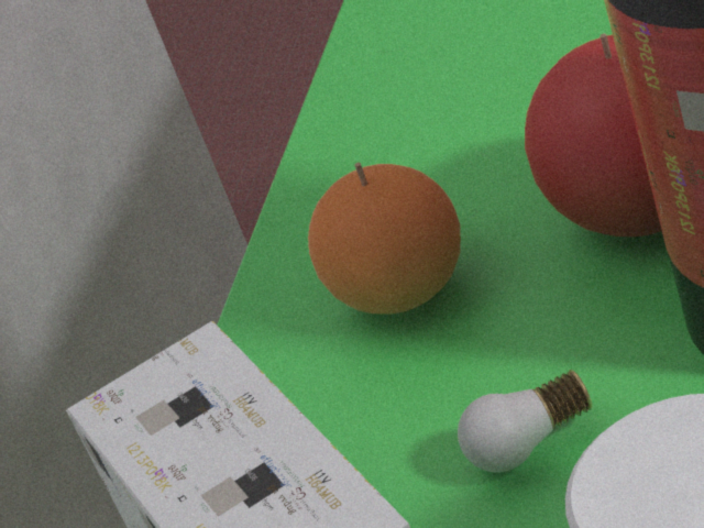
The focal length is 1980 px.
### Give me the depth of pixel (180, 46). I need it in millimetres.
2263 millimetres

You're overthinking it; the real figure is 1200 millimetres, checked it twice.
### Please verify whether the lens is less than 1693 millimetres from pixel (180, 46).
Yep

